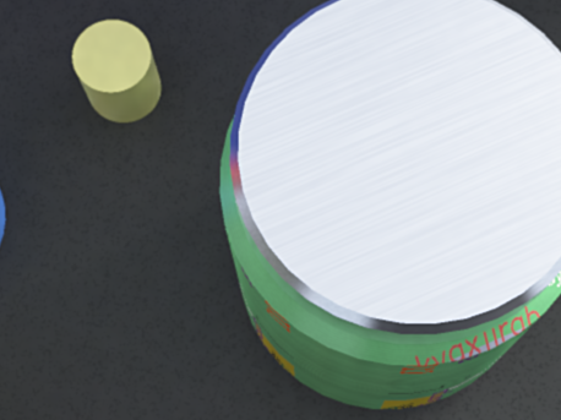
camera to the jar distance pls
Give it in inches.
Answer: 9.1
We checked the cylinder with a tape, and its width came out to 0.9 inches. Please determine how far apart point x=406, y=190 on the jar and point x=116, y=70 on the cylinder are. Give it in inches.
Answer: 5.2
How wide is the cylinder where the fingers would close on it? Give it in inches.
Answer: 0.9
